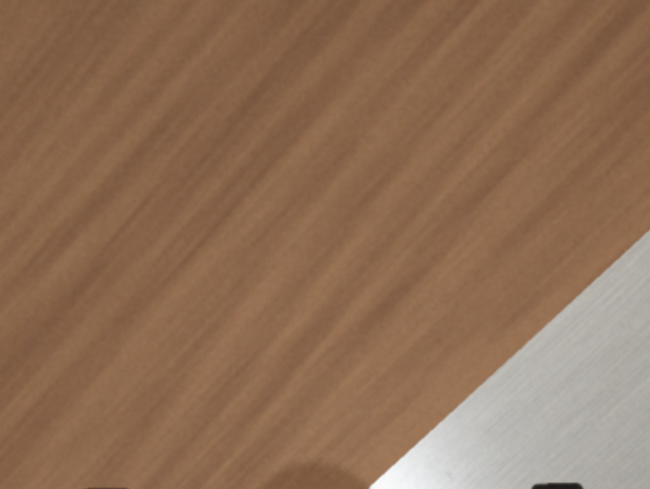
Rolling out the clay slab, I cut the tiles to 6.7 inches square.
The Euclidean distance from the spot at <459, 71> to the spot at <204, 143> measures 3.1 inches.
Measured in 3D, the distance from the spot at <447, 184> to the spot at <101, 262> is 4.4 inches.
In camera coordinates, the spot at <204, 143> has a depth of 8.9 inches.
